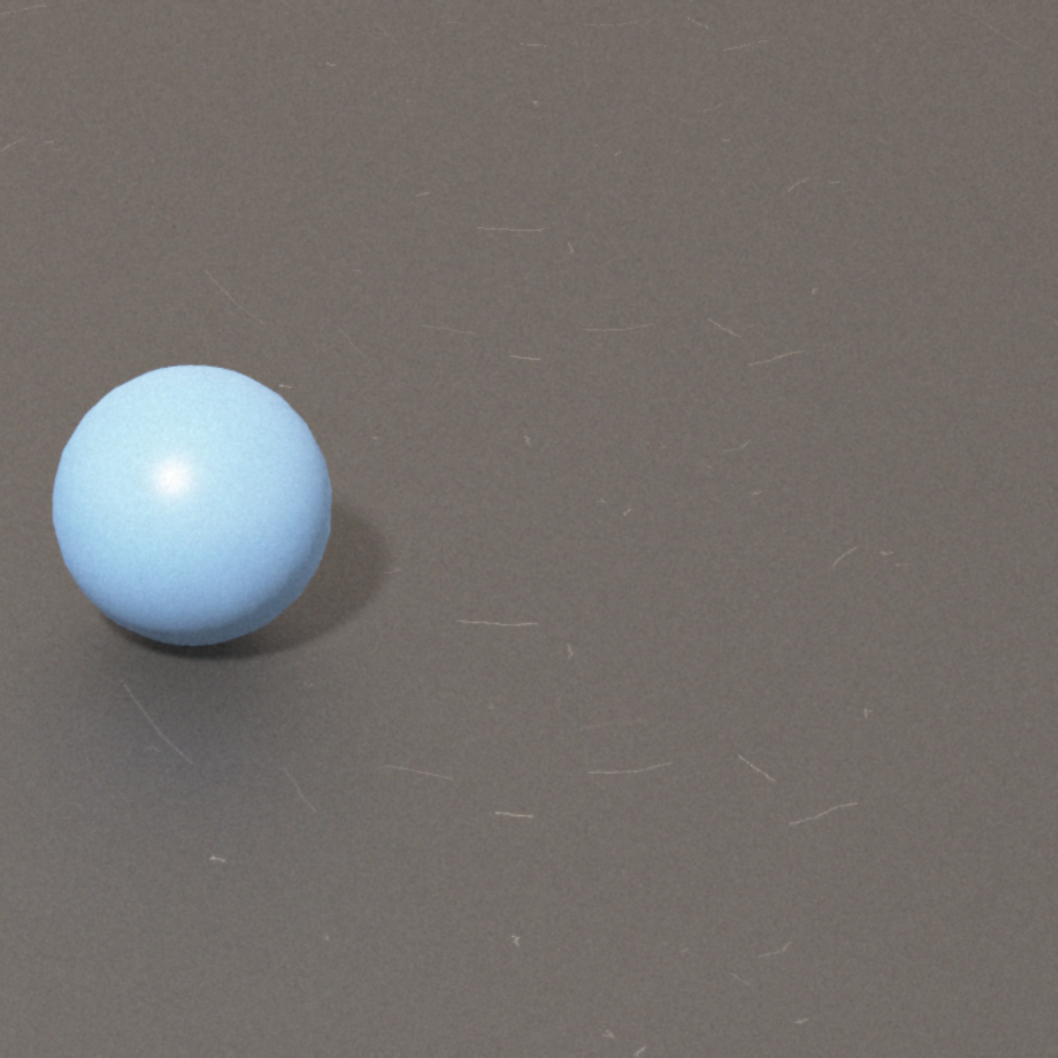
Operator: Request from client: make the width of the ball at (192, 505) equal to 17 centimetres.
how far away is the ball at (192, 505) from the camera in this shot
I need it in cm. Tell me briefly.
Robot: The ball at (192, 505) sits 94 centimetres from the camera.
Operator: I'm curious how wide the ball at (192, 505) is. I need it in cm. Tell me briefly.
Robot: Edge to edge, the ball at (192, 505) spans 7 centimetres.
